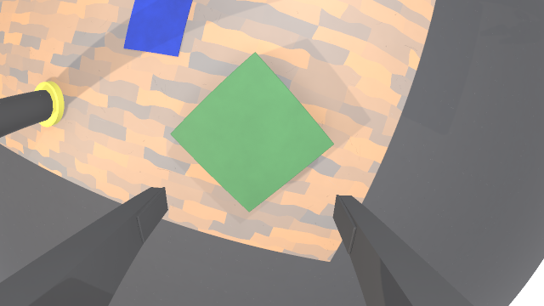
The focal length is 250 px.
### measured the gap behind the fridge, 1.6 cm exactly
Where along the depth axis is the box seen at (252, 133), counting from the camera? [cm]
The depth is 32.5 cm.

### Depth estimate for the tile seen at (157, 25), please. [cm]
Roughly 33.3 cm.

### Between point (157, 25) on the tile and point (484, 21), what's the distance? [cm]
Close to 173.1 cm.

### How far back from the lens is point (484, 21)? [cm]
Somewhere near 100.5 cm.

